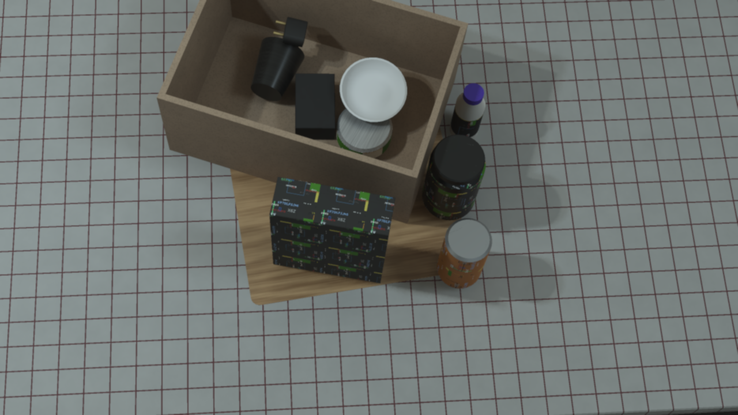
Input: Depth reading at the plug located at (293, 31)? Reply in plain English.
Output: 1.8 meters or so.
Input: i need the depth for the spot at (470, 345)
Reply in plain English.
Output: The camera is 1.72 meters from the spot at (470, 345).
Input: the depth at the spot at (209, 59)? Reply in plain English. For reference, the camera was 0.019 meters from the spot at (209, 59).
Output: That 0.019 meters doesn't fit this picture. I'd estimate 1.84 meters.
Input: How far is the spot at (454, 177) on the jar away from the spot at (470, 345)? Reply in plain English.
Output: About 0.25 meters.
